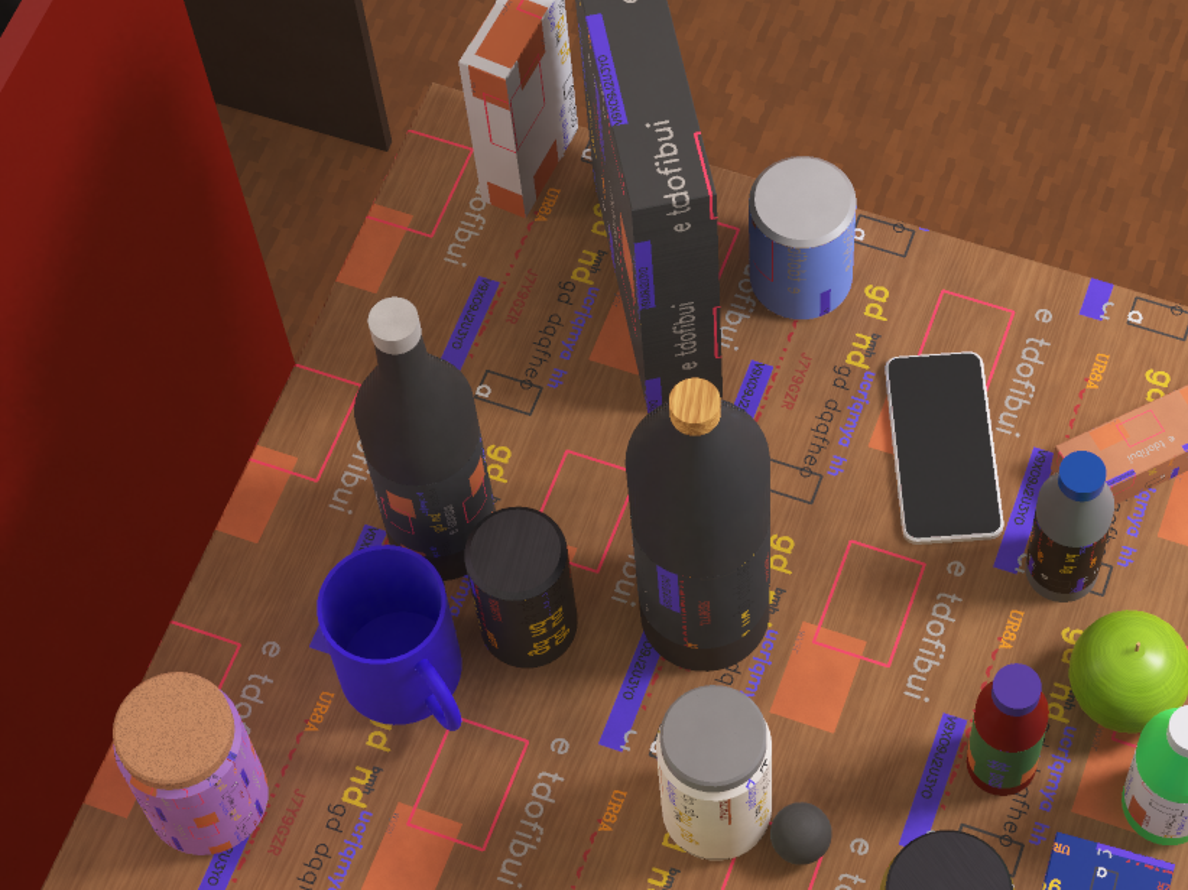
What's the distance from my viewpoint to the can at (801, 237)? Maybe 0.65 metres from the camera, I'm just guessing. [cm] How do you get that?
Actual size ≈ 7.2 cm
Edge pixels: (749, 238), (853, 238)
Apparent size = 853 - 749 = 104 px
Focal length ≈ 2880 px
Depth = focal length * actual size / apparent size = 2880 * 7.2 / 104 = 199.4 cm
